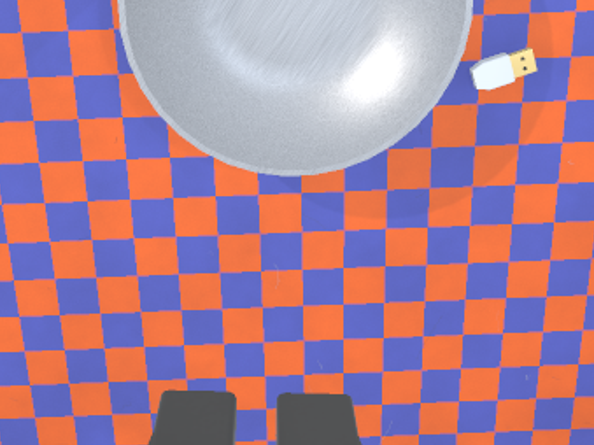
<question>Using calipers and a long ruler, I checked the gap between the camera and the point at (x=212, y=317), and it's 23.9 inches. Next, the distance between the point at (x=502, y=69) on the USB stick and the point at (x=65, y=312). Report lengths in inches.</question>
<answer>14.4 inches.</answer>
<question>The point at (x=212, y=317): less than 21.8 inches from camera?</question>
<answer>Nope.</answer>
